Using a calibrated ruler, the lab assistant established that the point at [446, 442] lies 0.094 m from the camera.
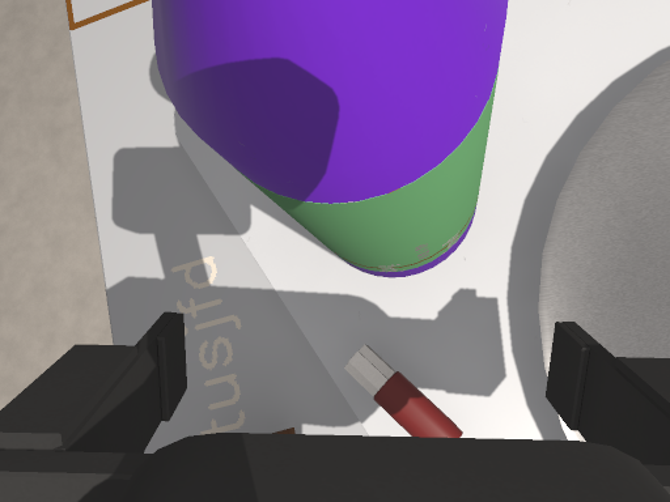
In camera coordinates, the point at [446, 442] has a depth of 0.094 m.
